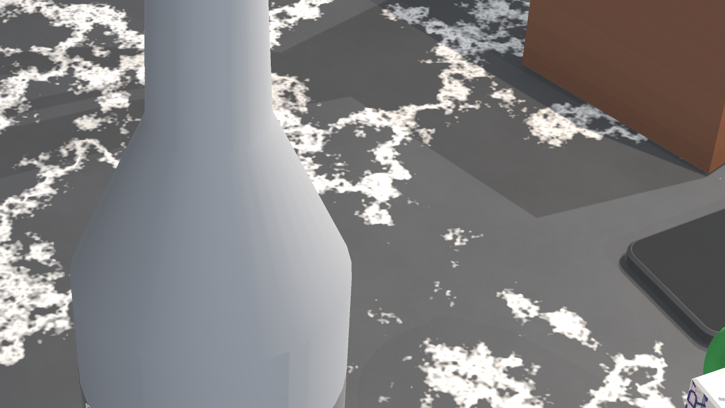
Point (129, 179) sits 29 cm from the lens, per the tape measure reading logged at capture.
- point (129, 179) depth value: 29 cm.
